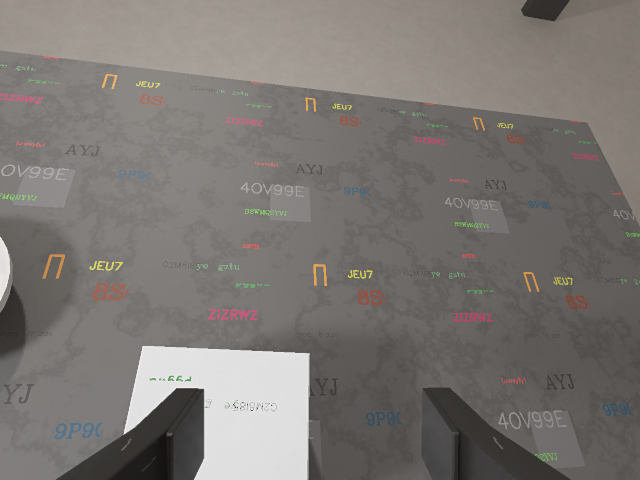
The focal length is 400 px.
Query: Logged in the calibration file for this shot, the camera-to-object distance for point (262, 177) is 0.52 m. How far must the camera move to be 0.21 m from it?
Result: It works out to 0.31 m.
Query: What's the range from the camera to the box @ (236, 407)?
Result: It's 0.275 m away.
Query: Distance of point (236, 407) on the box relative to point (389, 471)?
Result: Straight line: 0.194 m.
